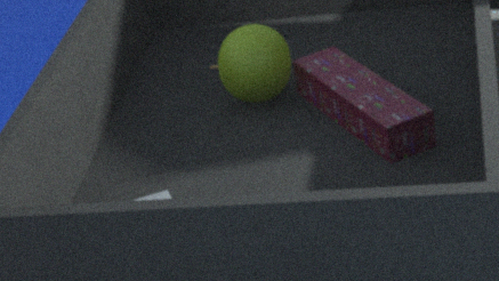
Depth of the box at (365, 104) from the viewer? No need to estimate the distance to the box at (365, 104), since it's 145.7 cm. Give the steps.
Depth ~ 145.7 cm, as given
So the depth is 145.7 cm.
